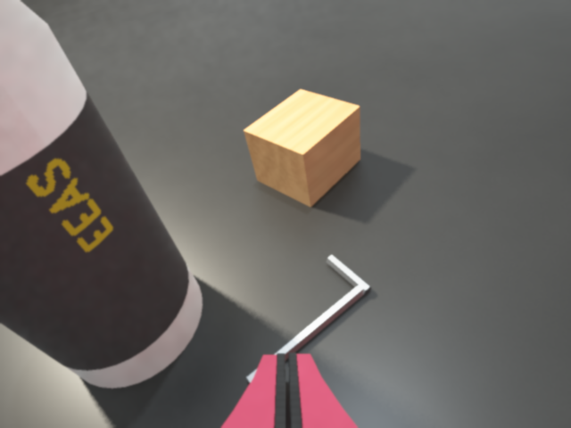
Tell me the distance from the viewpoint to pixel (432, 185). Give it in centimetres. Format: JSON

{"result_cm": 16.2}

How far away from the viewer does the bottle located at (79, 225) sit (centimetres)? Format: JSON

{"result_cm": 8}

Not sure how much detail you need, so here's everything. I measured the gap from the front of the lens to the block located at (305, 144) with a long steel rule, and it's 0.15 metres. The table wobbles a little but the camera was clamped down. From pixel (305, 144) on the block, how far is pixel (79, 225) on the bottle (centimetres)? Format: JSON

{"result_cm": 9.2}

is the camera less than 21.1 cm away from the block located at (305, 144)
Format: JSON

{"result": true}

